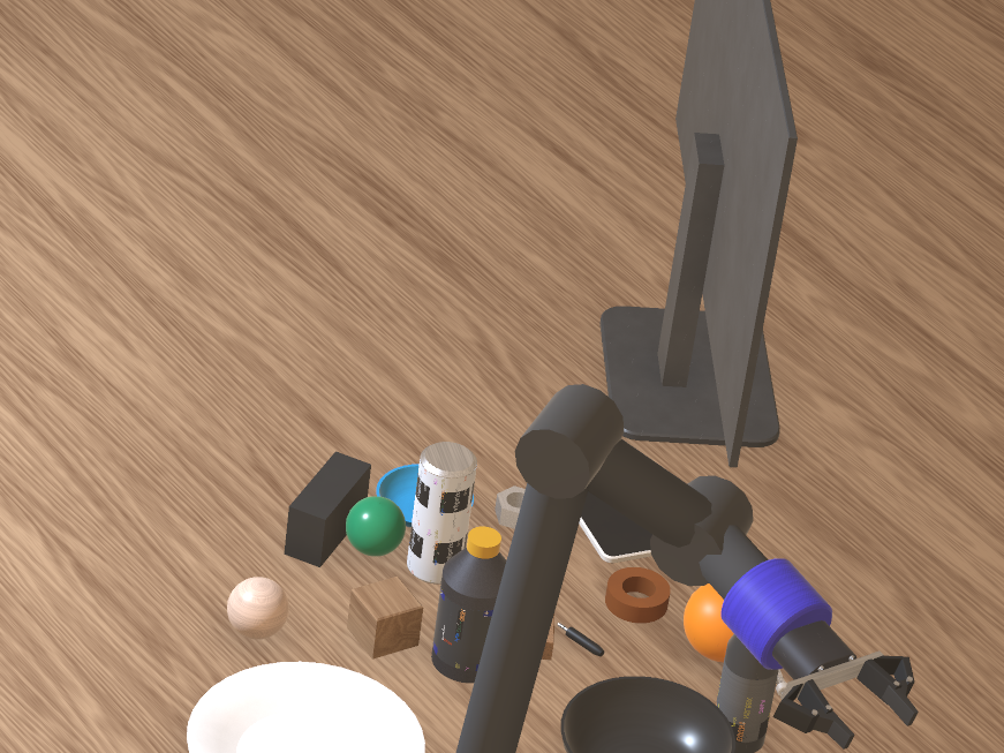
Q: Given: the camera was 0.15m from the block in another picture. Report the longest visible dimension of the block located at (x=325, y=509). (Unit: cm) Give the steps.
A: Depth ≈ 380.0 cm
Opposite edges: (297, 558), (351, 458)
Size in pixels = √((351 - 297)² + (558 - 458)²) = 114 px
Focal length ≈ 4030 px
True size = depth × size in pixels / focal length = 380.0 × 114 / 4030 = 10.7 cm
